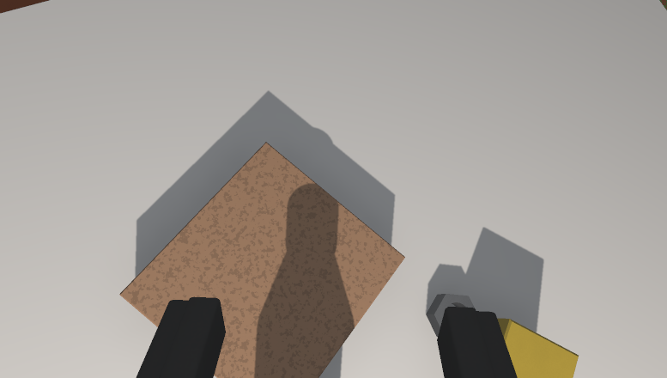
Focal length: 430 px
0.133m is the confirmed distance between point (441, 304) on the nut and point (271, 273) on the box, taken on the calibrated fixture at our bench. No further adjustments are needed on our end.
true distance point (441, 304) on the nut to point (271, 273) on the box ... 0.133m
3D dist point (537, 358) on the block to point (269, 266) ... 0.194m
